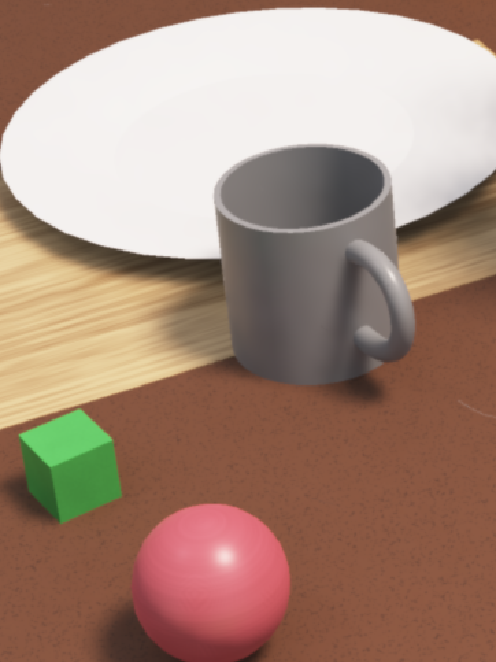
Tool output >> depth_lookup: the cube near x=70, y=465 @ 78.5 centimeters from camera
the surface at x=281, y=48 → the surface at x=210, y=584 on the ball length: 43.1 centimeters
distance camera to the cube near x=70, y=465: 78.5 centimeters
